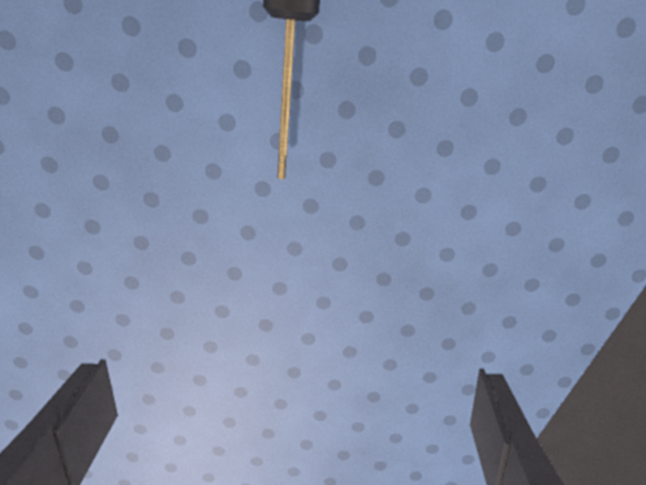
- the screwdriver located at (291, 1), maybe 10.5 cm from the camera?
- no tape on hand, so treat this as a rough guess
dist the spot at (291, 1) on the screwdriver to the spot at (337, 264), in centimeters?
Approx. 11 centimetres.
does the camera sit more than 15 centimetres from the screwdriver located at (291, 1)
Yes.
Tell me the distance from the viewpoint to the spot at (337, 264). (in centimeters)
Approx. 24.1 centimetres.
